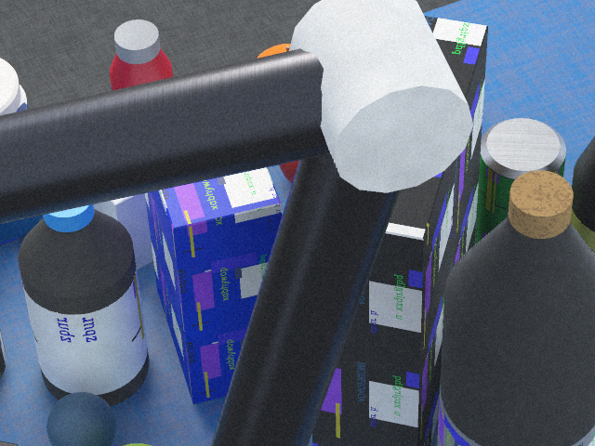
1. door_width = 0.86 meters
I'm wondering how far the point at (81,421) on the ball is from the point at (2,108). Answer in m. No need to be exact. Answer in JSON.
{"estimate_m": 0.21}
